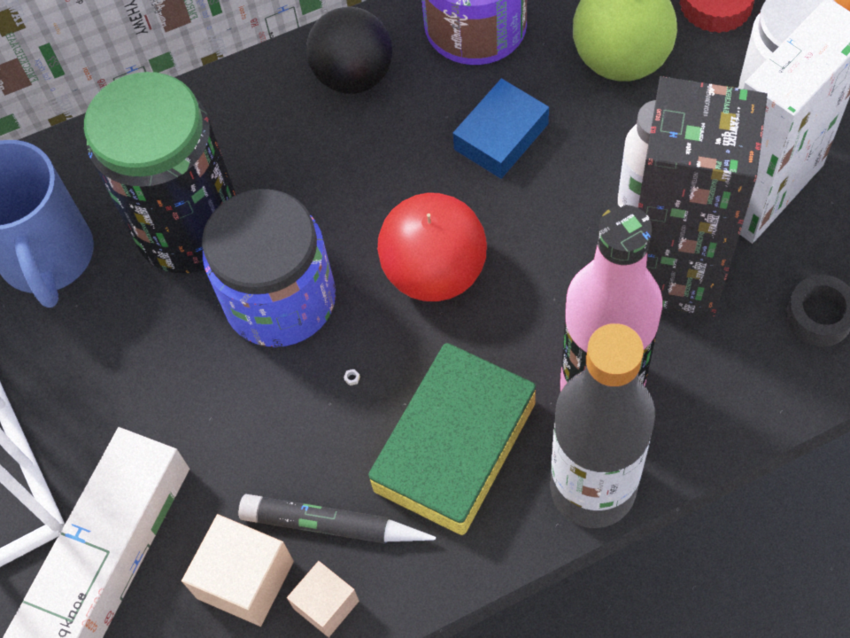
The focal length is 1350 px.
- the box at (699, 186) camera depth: 0.838 m.
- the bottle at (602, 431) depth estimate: 0.781 m.
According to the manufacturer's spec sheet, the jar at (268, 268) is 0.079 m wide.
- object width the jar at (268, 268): 0.079 m.
